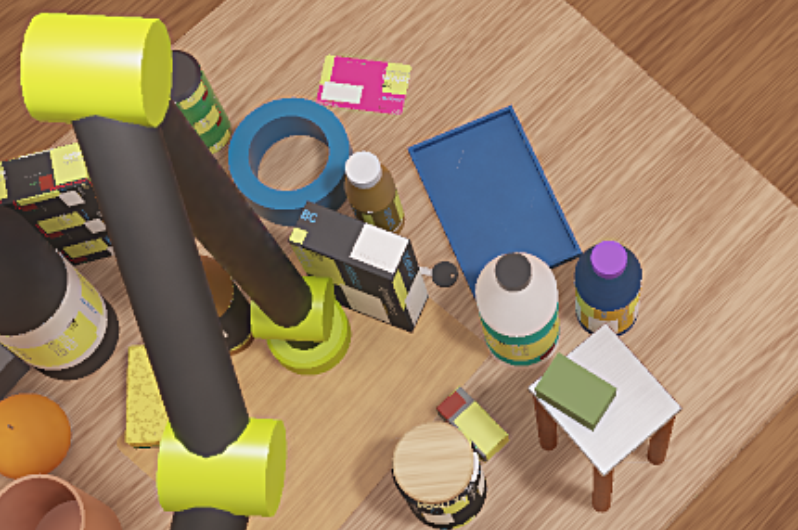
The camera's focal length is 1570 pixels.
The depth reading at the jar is 4.2 feet.
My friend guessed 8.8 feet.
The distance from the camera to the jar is 4.2 feet.
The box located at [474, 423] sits 4.6 feet from the camera.
